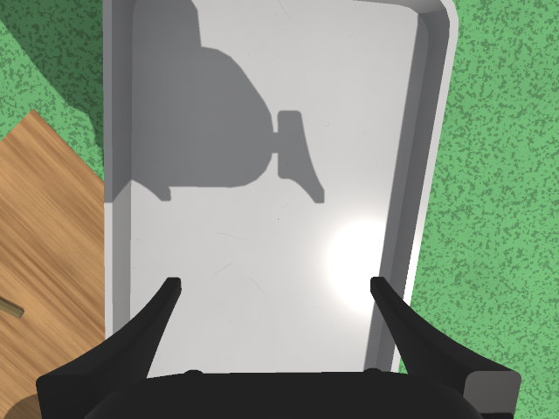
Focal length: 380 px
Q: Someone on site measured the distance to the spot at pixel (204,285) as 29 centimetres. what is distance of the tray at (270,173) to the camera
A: ~27.2 centimetres
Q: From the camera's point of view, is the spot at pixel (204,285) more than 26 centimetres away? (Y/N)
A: Y
